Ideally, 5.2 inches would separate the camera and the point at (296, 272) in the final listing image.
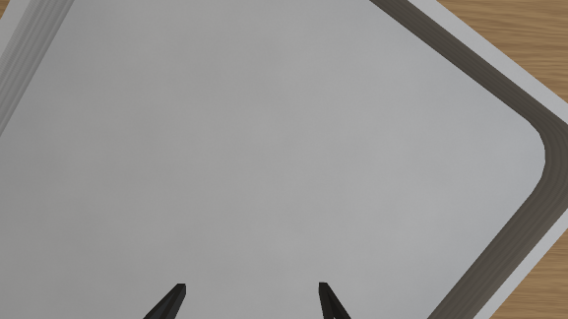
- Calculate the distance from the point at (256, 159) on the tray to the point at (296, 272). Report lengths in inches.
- 2.5 inches.
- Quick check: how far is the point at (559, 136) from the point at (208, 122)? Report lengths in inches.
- 6.5 inches.
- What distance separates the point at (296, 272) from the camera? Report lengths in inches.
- 6.5 inches.
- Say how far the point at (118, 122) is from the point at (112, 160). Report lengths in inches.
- 0.8 inches.
